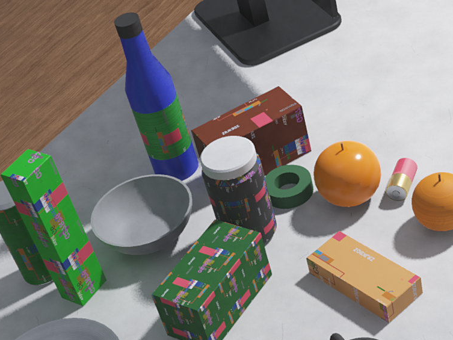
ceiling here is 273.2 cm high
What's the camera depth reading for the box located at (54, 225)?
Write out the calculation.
Physical span: about 5.6 cm
Endpoints: (32, 239), (77, 216)
Span in pixels = sqrt((77 - 32)^2 + (239 - 216)^2) = 51 px
Focal length: about 990 px
Distance from the camera = focal length * physical span / span in pixels = 990 * 5.6 / 51 = 108.7 cm
